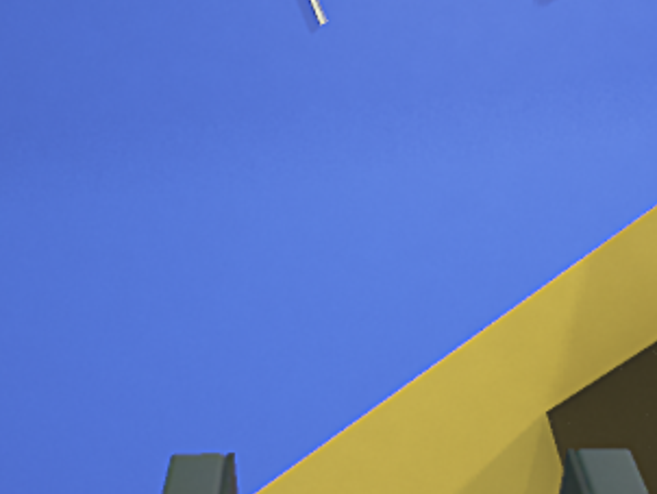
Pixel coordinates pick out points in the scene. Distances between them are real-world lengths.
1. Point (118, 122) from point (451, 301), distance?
about 20.3 cm
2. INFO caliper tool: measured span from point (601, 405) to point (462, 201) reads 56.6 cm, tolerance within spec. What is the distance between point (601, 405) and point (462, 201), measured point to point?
56.6 cm
